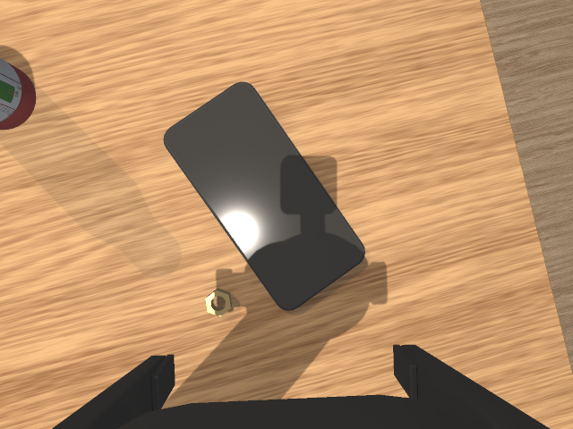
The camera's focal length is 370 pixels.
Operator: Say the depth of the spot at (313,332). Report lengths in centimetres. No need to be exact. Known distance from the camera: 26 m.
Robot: About 26 centimetres, going by the photo. Is 26 m a typo?
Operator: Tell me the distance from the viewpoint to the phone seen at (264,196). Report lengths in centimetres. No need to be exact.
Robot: Somewhere near 25 centimetres.
